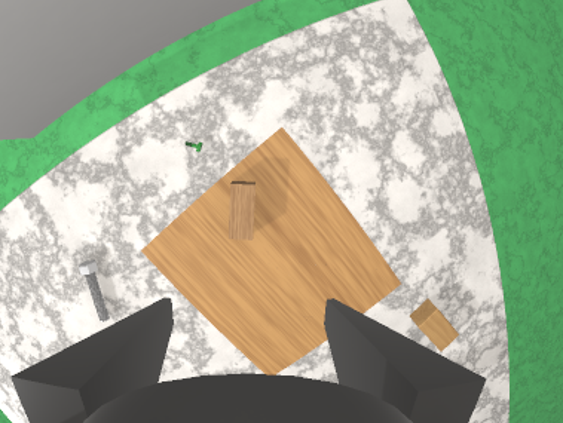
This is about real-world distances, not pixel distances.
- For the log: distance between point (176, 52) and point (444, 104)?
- The segment joining point (176, 52) and point (444, 104) has a length of 37 inches.
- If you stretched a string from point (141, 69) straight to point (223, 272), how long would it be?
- Going straight from point (141, 69) to point (223, 272) covers 36.7 inches.
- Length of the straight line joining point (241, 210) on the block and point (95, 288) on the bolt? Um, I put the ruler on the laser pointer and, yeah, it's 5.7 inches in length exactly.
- In the real scene, point (241, 210) on the block and point (95, 288) on the bolt are separated by 9.1 inches, point to point.
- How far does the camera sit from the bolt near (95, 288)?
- The depth at the bolt near (95, 288) is 16.2 inches.
